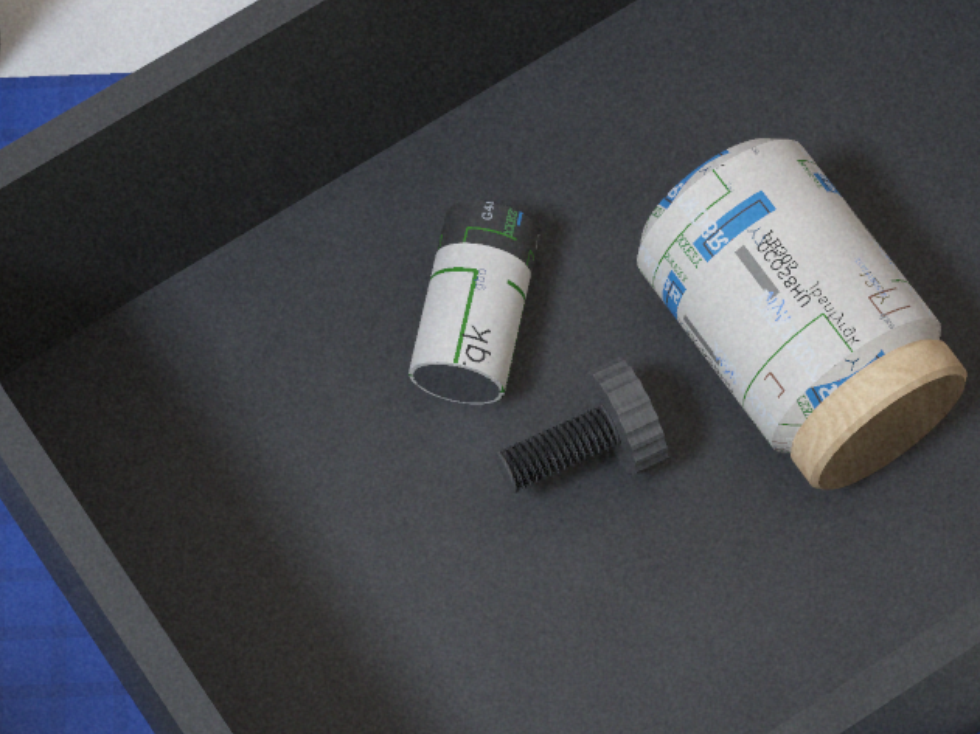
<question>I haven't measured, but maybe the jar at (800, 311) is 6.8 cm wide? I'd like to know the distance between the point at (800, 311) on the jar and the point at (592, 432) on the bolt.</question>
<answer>8.2 cm.</answer>
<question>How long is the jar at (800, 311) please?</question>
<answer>11.7 cm.</answer>
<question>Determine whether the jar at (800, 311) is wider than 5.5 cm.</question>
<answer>Yes.</answer>
